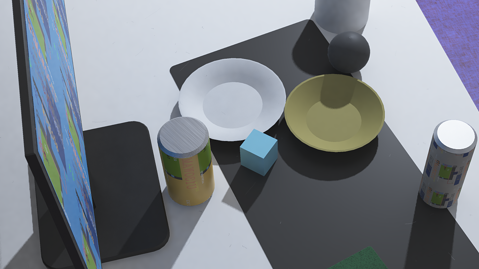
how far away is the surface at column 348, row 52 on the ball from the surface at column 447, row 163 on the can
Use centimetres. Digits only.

26.4

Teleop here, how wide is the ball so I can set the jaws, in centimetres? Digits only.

6.2

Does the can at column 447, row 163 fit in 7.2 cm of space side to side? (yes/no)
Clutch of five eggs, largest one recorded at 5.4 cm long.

yes

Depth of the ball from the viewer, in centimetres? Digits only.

115.8

